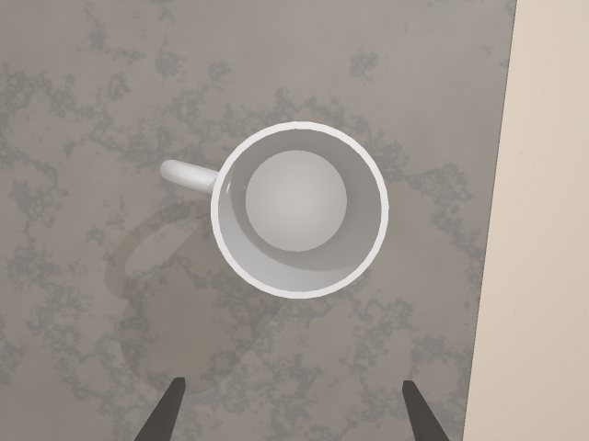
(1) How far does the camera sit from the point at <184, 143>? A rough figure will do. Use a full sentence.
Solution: Measured from the camera, the point at <184, 143> is 27 cm away.
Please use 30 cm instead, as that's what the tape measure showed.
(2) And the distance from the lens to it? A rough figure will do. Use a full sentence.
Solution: Relative to the camera, the point at <184, 143> sits at a depth of 30 cm.
